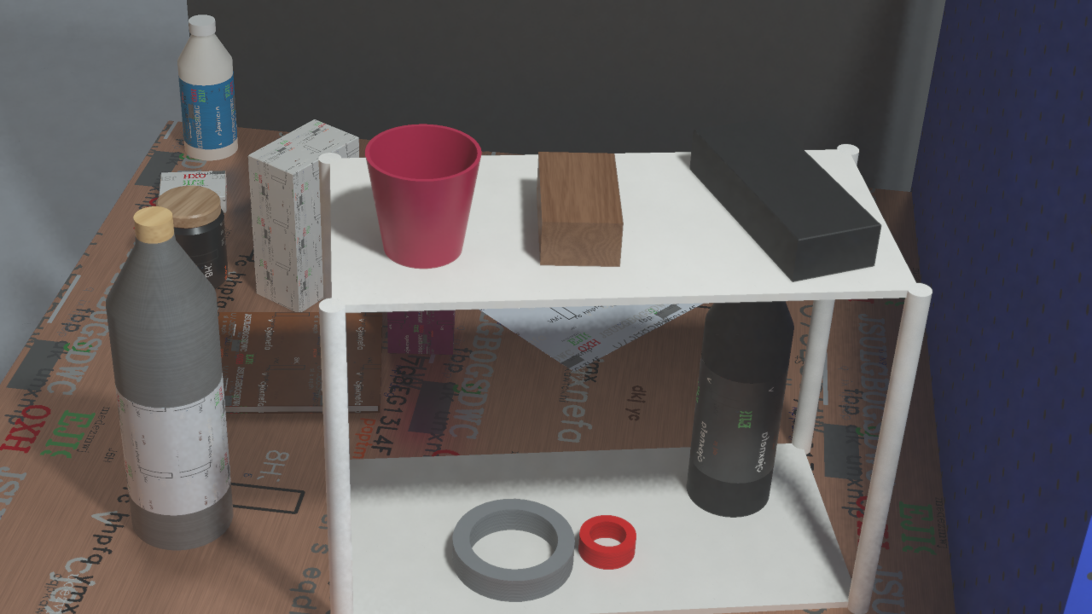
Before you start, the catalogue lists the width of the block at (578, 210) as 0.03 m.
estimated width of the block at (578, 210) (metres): 0.03
